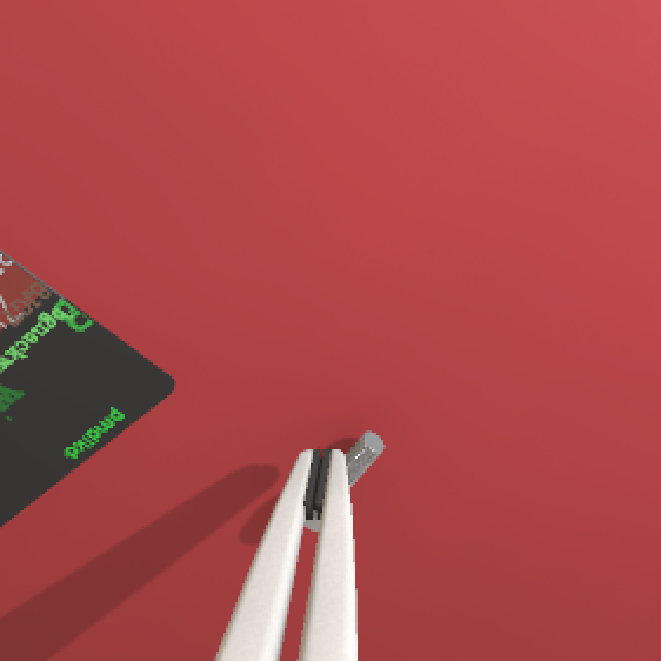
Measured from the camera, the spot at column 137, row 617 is 21 cm away.
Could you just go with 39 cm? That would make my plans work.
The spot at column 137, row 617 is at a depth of 21 cm.
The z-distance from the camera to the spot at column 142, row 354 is 16 cm.
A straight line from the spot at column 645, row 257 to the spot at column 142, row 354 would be 11 cm long.
